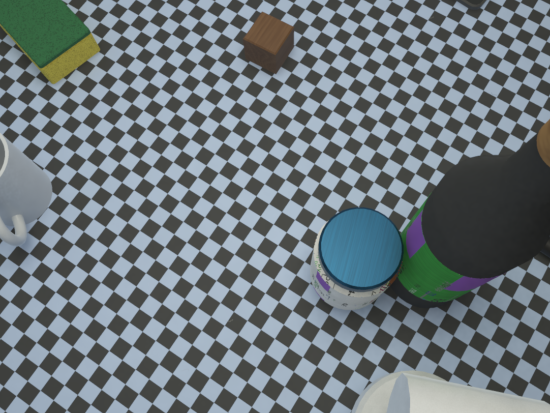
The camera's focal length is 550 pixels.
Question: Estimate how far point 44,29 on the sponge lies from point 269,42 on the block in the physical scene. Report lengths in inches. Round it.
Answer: 9 in

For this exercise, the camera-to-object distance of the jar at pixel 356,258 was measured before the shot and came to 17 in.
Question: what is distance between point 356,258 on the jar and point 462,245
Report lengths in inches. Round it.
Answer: 4 in

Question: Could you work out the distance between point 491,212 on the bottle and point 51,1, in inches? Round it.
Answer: 20 in

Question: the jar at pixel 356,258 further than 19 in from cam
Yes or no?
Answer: no

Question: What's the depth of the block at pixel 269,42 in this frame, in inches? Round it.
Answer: 22 in

